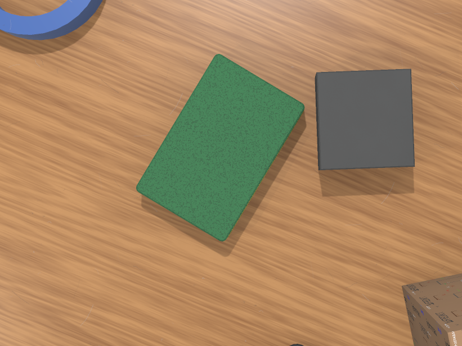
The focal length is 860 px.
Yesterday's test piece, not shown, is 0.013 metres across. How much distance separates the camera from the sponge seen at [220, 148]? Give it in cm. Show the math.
True size ≈ 10.8 cm
Endpoints: (179, 216), (261, 79)
Size in the image = √((261 − 179)² + (216 − 79)²) = 160 px
Distance = focal length × true size / size in the image = 860 × 10.8 / 160 = 58.0 cm
